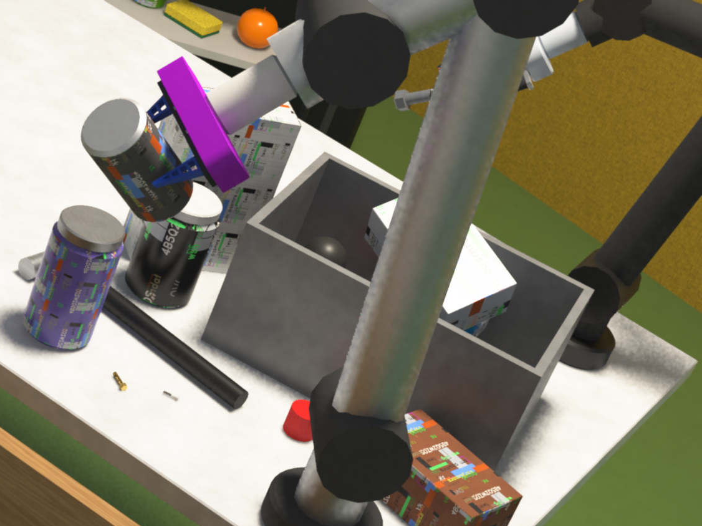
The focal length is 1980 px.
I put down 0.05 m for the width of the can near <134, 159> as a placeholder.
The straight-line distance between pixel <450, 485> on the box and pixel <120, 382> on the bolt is 0.39 m.
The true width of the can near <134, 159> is 0.06 m.
